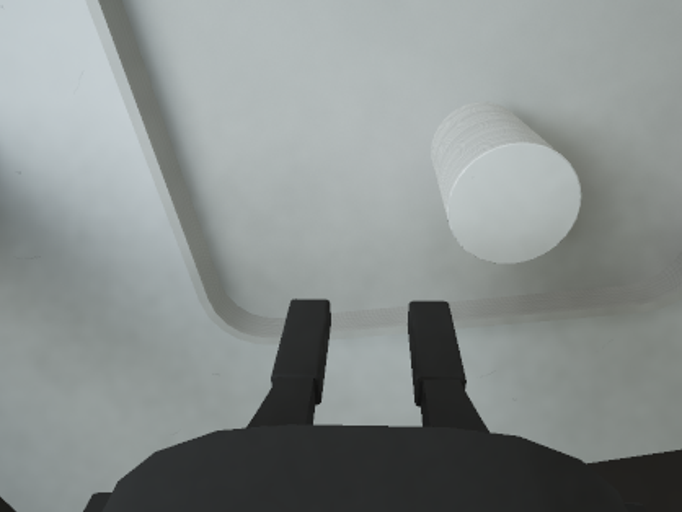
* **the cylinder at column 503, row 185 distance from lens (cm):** 16.4
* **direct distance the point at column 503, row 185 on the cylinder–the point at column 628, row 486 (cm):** 54.4
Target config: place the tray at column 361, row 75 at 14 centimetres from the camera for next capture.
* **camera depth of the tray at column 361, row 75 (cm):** 22.7
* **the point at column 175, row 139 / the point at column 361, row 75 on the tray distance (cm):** 10.8
